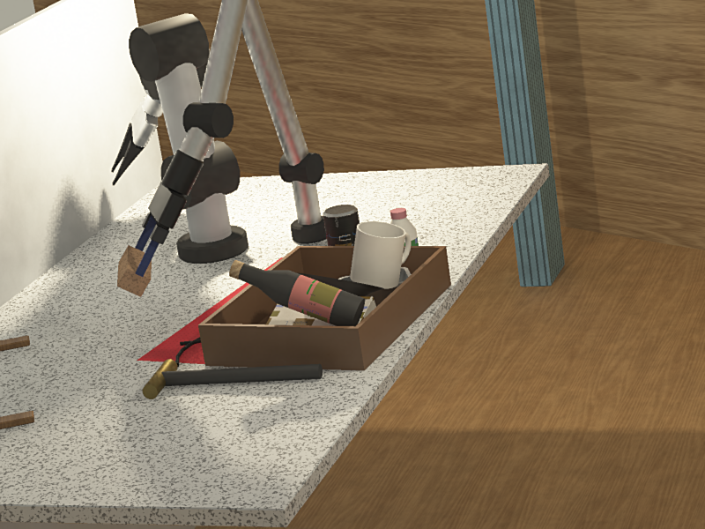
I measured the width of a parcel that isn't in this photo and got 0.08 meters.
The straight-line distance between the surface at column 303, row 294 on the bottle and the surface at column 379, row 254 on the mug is 0.19 meters.
